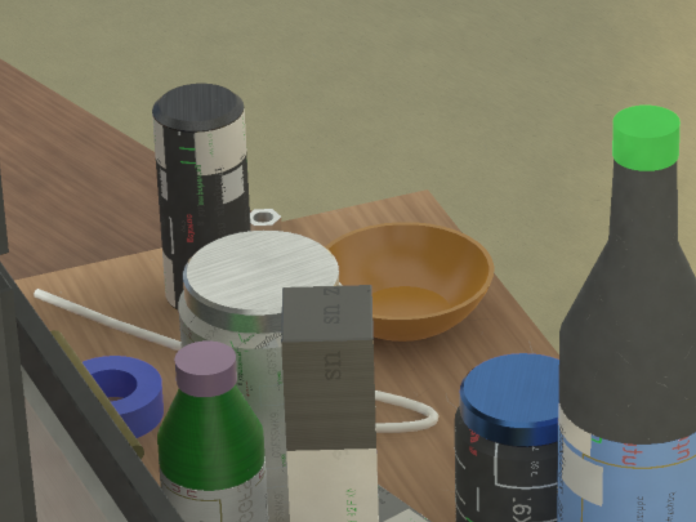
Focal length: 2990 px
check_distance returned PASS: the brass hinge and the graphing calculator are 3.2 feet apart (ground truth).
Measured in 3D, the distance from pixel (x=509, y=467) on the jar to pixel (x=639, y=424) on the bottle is 0.4 feet.
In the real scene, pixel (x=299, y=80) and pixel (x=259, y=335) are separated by 6.7 feet, point to point.
